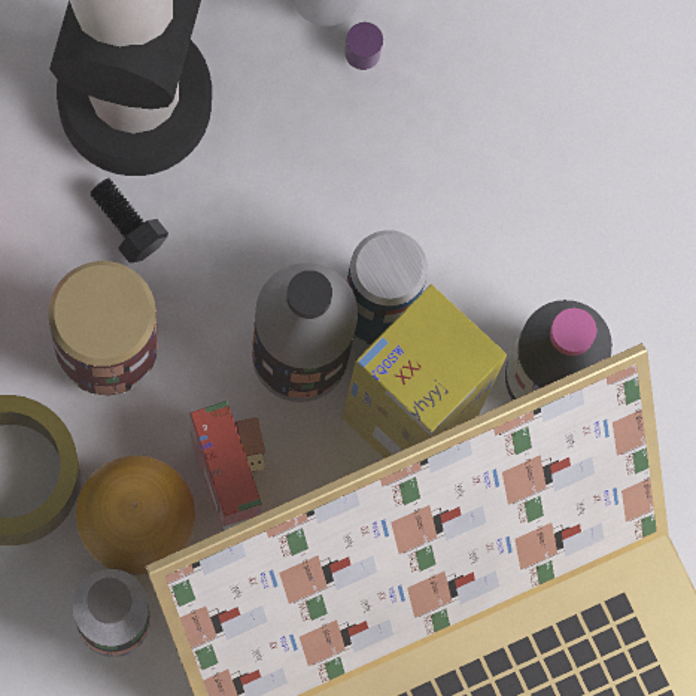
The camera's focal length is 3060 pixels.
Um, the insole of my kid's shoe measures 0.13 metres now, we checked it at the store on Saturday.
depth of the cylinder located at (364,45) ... 2.23 metres
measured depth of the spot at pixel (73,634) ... 2.16 metres
